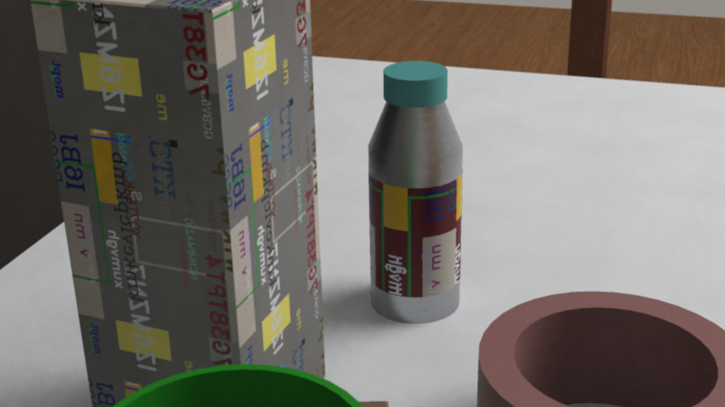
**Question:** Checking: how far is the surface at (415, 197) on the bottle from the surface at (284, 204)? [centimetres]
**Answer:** 10.8 cm

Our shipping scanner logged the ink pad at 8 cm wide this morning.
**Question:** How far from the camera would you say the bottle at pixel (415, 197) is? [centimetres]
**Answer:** 48.8 cm

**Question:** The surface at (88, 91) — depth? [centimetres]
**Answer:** 35.6 cm

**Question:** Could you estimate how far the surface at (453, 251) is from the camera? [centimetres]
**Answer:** 51 cm

